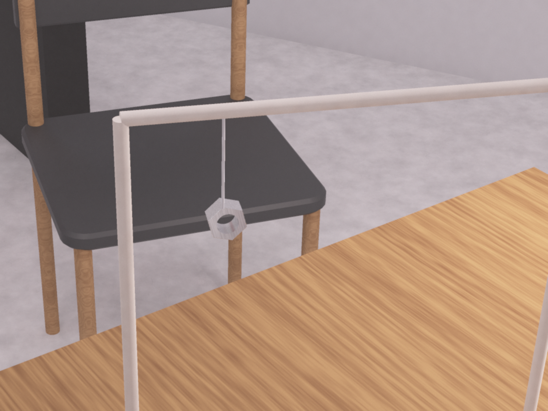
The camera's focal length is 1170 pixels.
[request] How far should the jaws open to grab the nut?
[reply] The nut: about 2.5 centimetres.
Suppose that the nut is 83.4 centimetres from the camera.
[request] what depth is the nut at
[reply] The depth is 83.4 centimetres.
